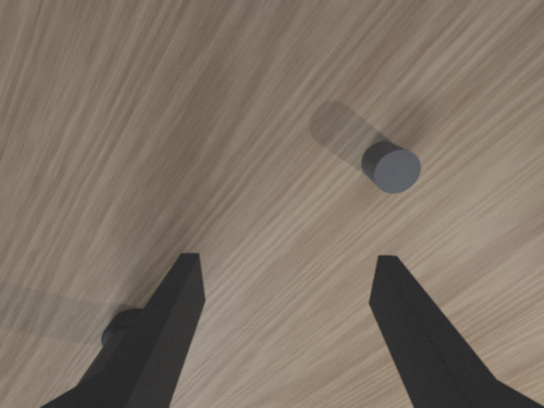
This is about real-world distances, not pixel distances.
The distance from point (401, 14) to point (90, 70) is 23.9 centimetres.
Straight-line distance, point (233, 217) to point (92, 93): 15.6 centimetres.
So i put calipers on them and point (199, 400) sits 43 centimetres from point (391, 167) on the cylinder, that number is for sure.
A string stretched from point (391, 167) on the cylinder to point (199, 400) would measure 43 centimetres.
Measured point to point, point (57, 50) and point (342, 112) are 23.3 centimetres apart.
